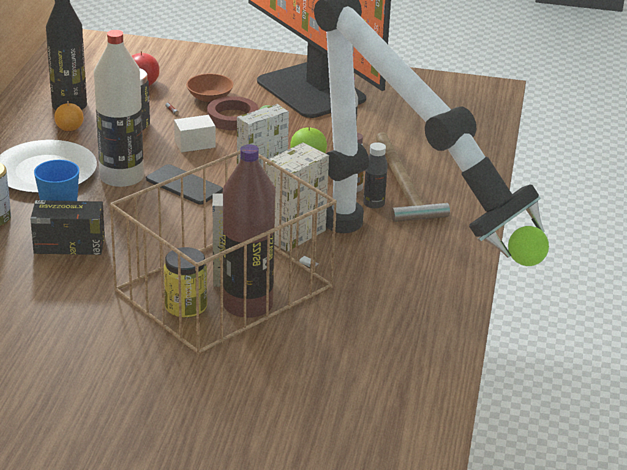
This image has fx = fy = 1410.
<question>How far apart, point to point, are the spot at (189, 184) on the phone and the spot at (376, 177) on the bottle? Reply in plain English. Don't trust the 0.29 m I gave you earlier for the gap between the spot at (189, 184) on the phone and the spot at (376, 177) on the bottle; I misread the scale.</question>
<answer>The 3D distance between the spot at (189, 184) on the phone and the spot at (376, 177) on the bottle comes to 0.37 m.</answer>
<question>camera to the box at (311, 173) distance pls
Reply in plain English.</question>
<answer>The depth of the box at (311, 173) is 2.57 m.</answer>
